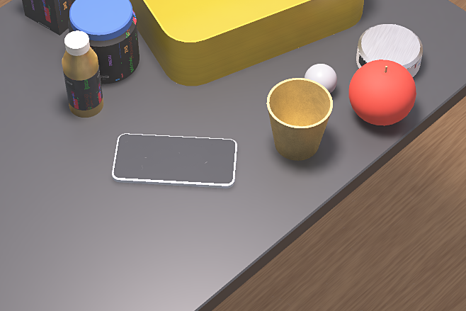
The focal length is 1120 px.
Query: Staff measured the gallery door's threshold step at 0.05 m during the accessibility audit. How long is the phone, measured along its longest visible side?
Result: ~0.15 m
